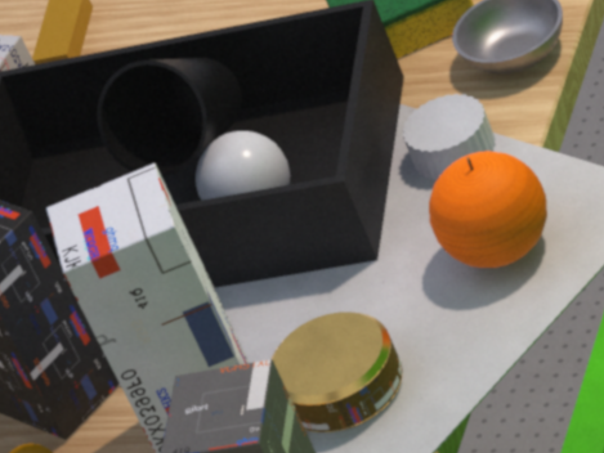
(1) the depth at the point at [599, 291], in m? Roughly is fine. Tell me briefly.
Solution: I'd estimate 3.5 m.
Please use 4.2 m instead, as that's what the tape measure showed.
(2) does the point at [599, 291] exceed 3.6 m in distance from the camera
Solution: Yes.
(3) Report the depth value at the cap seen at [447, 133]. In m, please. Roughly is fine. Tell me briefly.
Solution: 2.7 m from the camera.
